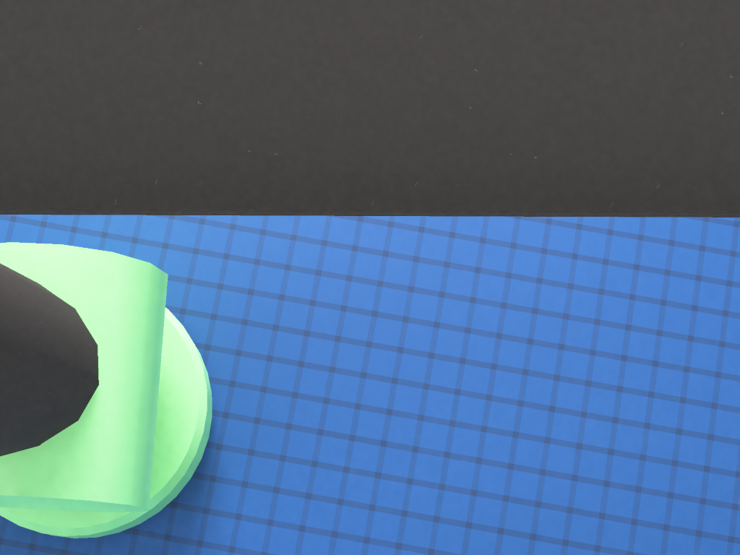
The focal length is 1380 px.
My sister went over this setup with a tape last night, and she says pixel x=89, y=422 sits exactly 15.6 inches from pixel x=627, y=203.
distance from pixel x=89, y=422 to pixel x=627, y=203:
15.6 inches
